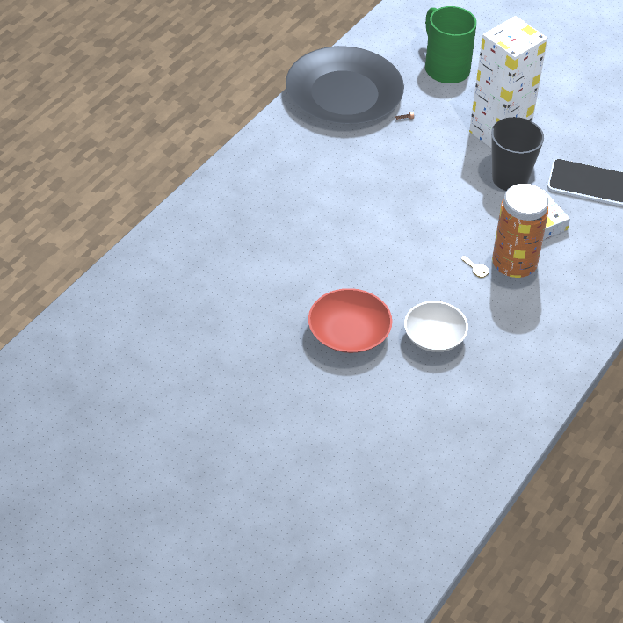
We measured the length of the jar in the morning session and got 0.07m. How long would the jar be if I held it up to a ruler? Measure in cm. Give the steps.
Actual span ≈ 7.0 cm (from the question)
Answer: 7.0 cm
